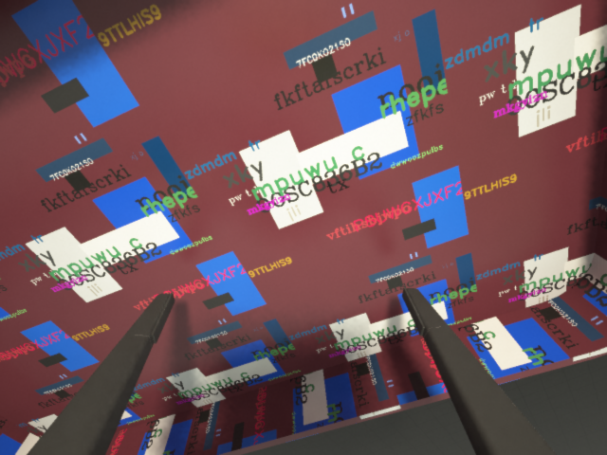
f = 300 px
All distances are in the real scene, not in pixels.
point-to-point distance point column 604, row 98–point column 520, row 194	4 centimetres
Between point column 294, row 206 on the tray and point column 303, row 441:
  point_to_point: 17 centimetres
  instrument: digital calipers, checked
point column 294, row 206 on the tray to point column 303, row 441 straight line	17 centimetres
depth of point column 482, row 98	9 centimetres
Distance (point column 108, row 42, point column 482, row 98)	11 centimetres
